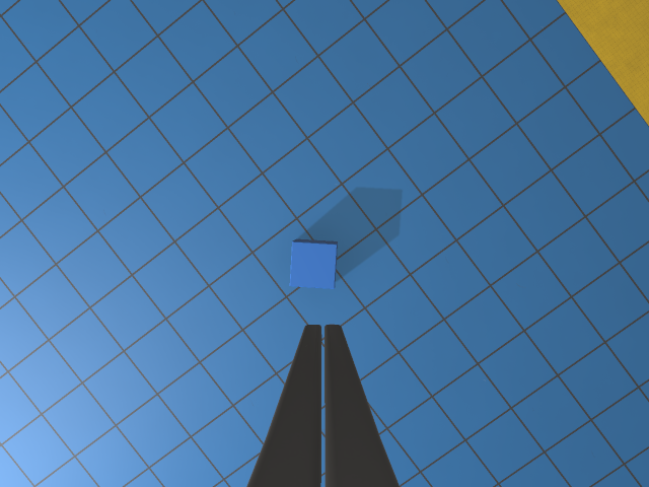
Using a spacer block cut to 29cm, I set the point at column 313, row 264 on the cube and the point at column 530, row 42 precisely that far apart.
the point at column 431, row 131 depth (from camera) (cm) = 43
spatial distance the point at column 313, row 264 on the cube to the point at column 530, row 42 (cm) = 29
